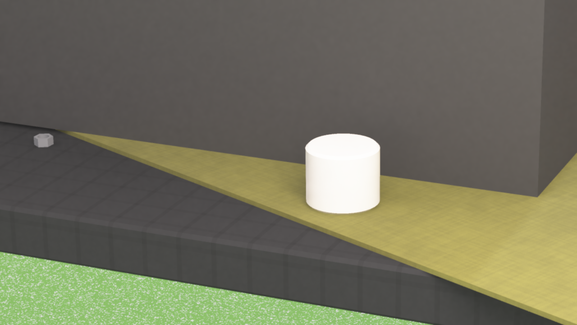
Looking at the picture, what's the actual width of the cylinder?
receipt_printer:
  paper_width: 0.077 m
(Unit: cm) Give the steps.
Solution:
Distance ~ 86.8 cm
Opposite edges: (305, 174), (379, 174)
Span in the image = 379 - 305 = 74 px
Focal length ~ 1700 px
True span = distance * span in the image / focal length = 86.8 * 74 / 1700 = 3.8 cm
